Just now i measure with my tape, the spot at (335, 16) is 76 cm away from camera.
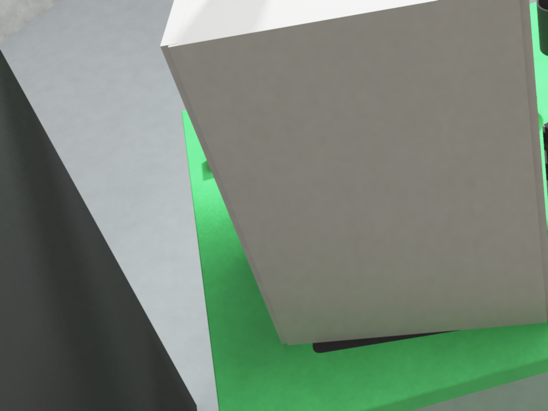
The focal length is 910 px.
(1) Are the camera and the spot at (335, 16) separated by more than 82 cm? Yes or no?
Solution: no
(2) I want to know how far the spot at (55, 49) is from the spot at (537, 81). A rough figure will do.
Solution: 238 cm
